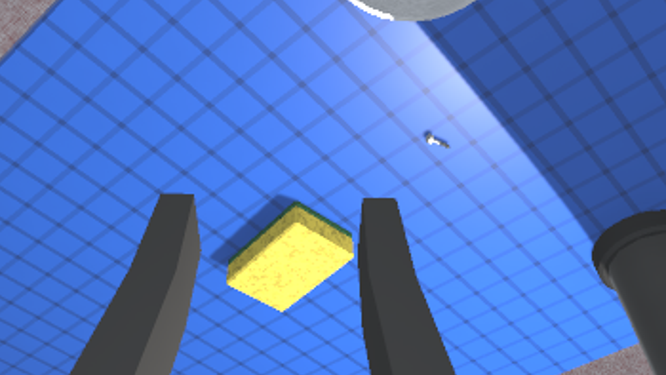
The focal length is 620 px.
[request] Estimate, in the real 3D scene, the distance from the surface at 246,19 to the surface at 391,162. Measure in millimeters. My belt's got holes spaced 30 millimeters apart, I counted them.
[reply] 164
